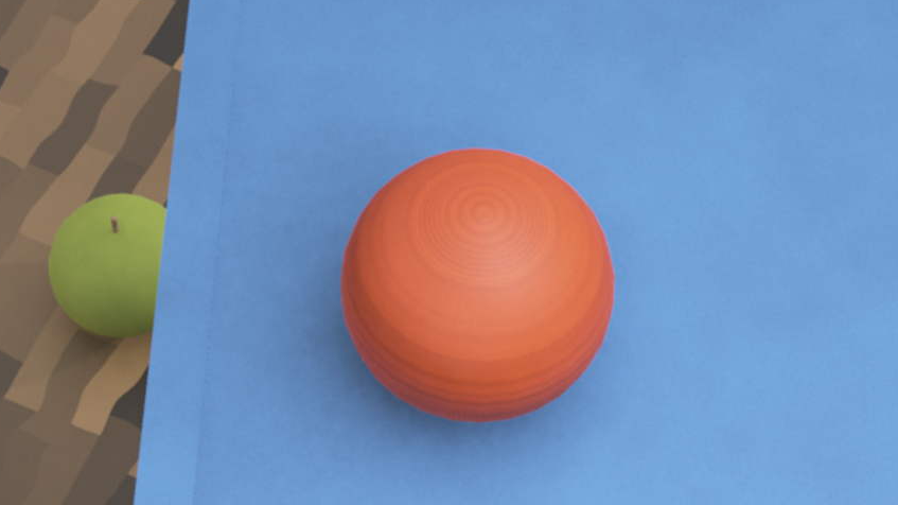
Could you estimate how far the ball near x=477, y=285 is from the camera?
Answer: 445 mm
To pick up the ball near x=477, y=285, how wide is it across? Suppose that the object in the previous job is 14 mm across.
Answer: 55 mm
